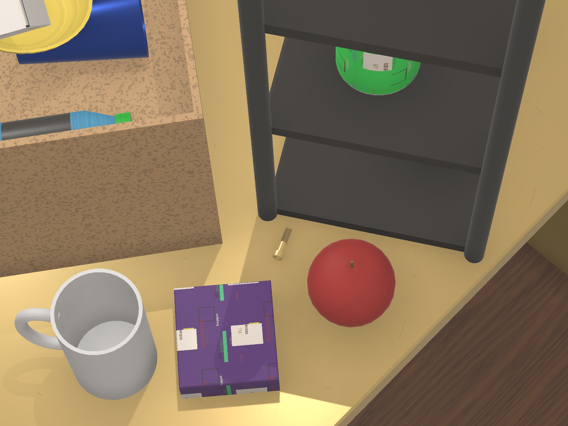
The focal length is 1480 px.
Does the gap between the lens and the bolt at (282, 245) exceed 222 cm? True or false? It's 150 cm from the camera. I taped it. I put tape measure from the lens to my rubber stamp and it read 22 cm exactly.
false
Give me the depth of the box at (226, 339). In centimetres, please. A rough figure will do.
The depth is 143 cm.
